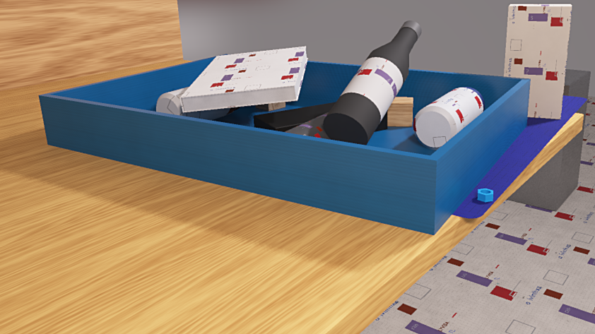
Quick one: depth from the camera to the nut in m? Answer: 0.58
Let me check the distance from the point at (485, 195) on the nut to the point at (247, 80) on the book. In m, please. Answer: 0.394
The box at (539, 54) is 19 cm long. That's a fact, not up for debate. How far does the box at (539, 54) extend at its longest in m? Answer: 0.19
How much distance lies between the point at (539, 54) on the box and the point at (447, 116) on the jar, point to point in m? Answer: 0.267
